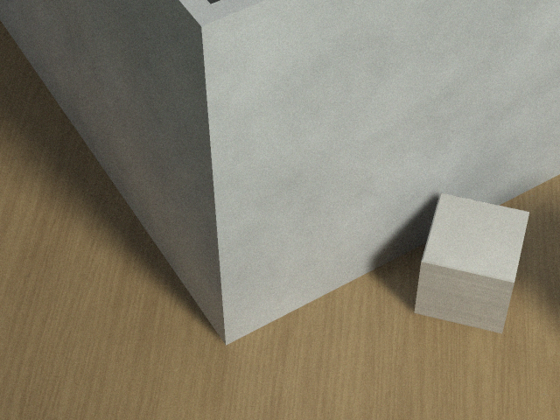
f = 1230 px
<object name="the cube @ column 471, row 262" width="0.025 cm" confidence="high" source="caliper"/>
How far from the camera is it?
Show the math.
0.025 cm can't be right, so I'll go by the picture.
Physical span ~ 4.6 cm
Opposite edges: (424, 252), (515, 272)
Span in the image = sqrt((515 - 424)**2 + (272 - 252)**2) = 93 px
Depth = focal length * physical span / span in the image = 1230 * 4.6 / 93 = 60.8 cm
